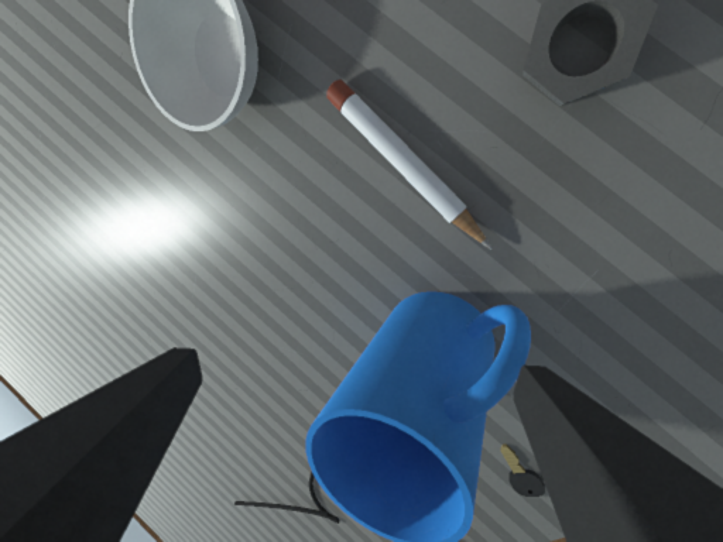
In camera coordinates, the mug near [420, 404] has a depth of 13.1 cm.
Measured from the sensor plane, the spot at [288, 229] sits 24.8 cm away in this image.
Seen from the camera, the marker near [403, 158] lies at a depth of 18.3 cm.
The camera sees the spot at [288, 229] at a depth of 24.8 cm.
